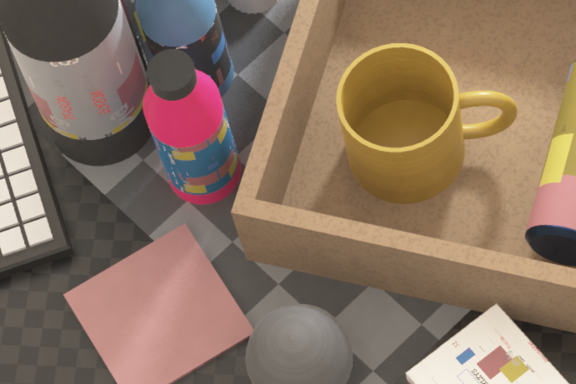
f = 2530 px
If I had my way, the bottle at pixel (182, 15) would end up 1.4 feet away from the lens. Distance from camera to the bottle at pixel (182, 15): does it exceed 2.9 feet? yes
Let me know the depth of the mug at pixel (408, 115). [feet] roughly 5.6 feet
